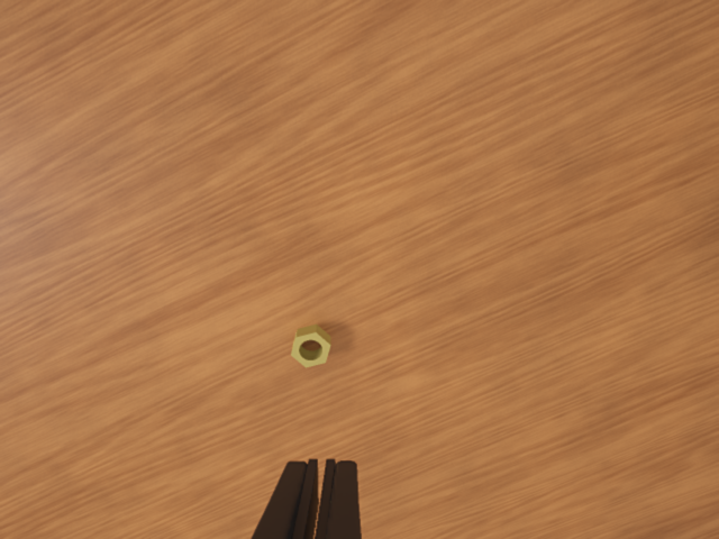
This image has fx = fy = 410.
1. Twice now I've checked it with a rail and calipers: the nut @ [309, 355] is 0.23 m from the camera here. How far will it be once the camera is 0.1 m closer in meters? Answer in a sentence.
Going by the figure you gave, it's 0.13 m.
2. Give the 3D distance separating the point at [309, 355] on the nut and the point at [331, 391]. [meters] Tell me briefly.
Straight line: 0.031 m.
